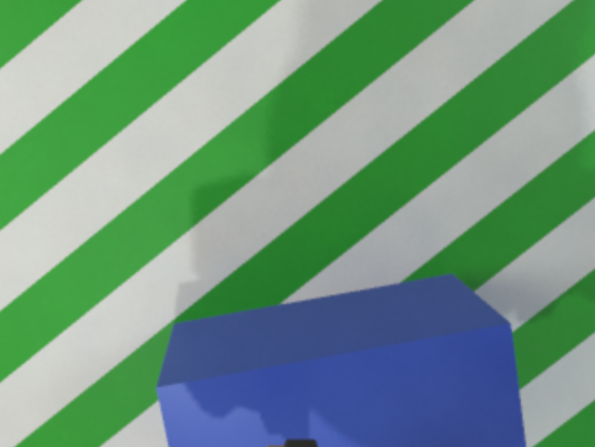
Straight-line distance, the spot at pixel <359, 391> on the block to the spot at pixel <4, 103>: 12.4 cm.
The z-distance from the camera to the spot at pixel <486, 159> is 20 cm.
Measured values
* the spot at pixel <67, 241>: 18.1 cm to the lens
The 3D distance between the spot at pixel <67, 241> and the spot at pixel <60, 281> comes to 1.2 cm.
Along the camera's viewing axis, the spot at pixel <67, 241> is 18.1 cm out.
